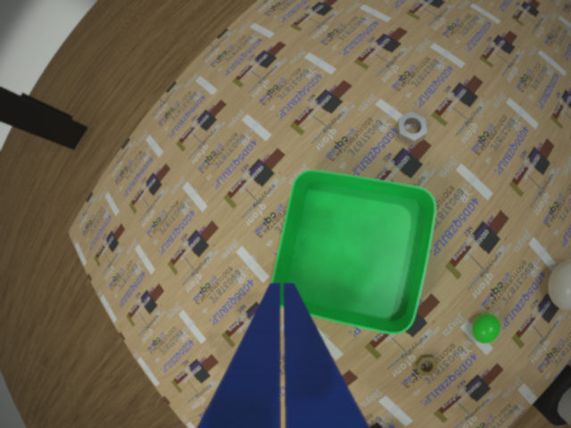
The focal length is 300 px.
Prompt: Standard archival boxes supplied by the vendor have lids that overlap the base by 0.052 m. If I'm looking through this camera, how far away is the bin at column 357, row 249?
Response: 0.38 m

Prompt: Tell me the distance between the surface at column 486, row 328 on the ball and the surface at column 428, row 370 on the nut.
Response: 0.095 m

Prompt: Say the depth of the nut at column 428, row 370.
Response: 0.321 m

